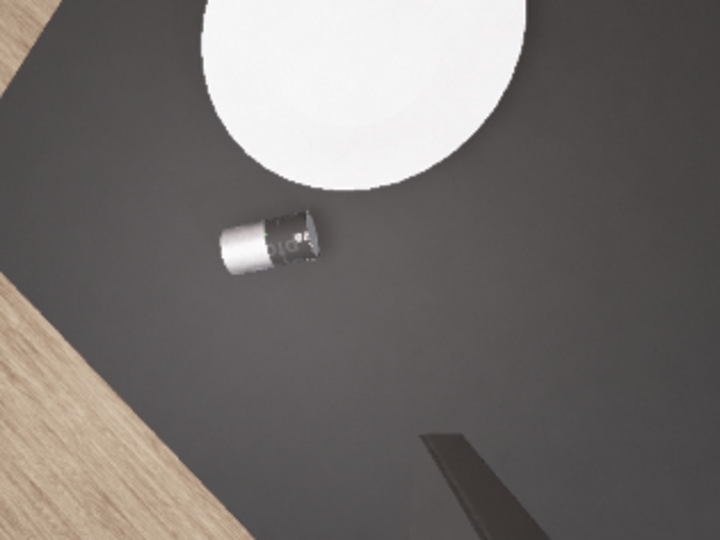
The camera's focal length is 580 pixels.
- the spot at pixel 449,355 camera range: 407 mm
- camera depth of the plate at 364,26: 390 mm
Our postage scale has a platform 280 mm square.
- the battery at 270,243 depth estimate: 379 mm
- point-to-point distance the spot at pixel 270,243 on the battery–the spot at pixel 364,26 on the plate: 158 mm
